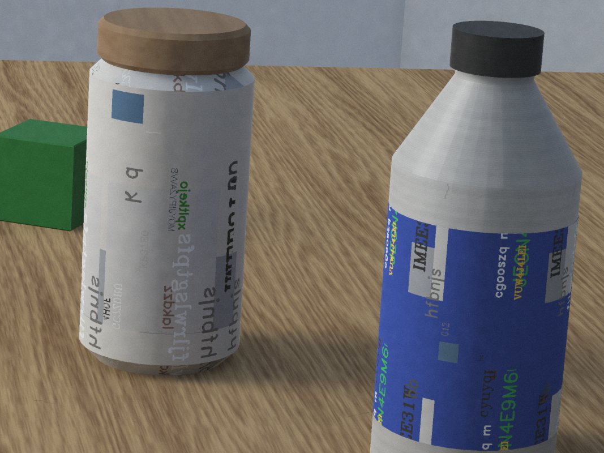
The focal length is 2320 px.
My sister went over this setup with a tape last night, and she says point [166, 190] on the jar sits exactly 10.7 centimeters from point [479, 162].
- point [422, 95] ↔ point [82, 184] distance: 28.4 centimeters.
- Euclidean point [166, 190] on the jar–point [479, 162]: 10.7 centimeters.
